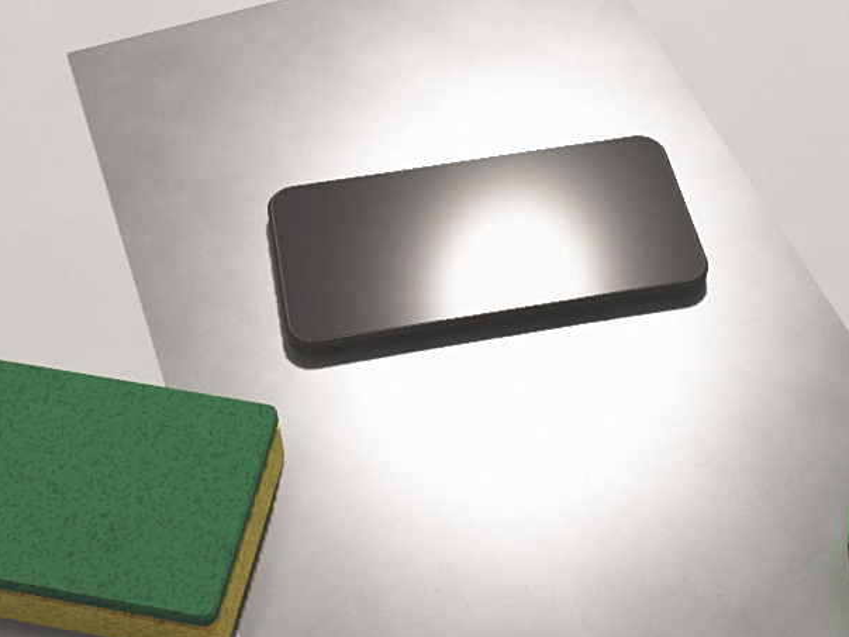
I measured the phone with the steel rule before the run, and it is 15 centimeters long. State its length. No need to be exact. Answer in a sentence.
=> The longest visible dimension of the phone is 15 centimeters.
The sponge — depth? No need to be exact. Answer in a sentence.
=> The depth of the sponge is 44 centimeters.
